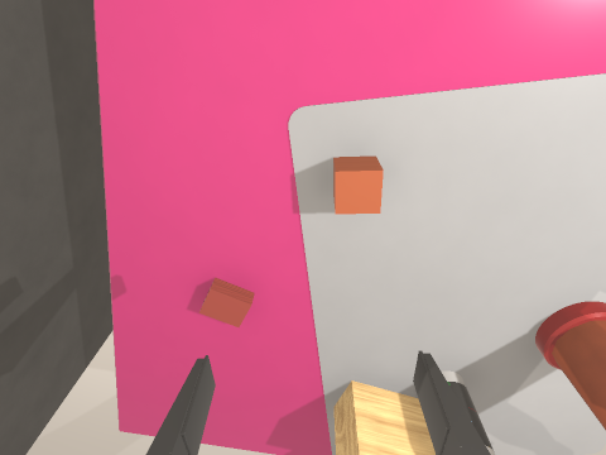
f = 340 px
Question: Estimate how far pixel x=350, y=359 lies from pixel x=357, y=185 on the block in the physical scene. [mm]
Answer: 243 millimeters

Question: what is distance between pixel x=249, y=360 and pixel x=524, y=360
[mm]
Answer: 332 millimeters

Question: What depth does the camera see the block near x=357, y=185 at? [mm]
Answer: 265 millimeters

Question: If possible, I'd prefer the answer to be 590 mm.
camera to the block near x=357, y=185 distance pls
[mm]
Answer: 265 millimeters

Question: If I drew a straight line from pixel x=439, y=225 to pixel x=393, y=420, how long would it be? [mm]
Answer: 246 millimeters

